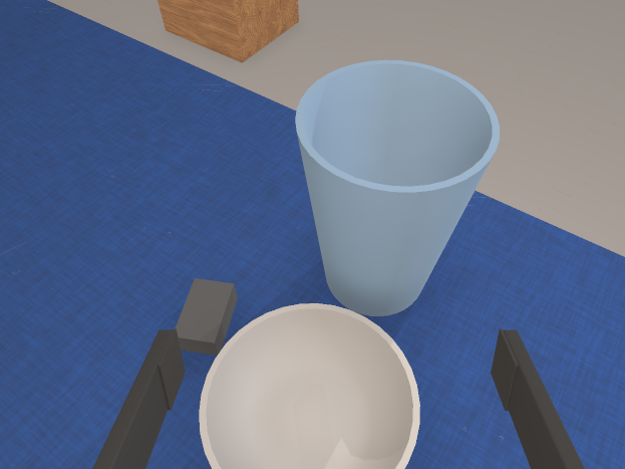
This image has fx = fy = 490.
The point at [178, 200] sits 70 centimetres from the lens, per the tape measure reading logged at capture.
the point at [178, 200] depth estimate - 70 centimetres
